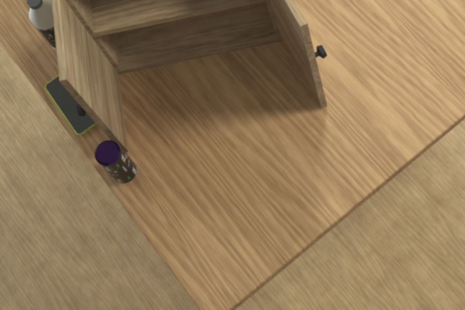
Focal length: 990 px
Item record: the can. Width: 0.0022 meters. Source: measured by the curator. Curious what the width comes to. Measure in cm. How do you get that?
0.0022 meters can't be right, so I'll go by the picture.
Distance ≈ 198.8 cm
Opposite edges: (106, 170), (125, 152)
Apparent span = sqrt((125 - 106)^2 + (170 - 152)^2) = 26 px
Real span = distance * apparent span / focal length = 198.8 * 26 / 990 = 5.2 cm
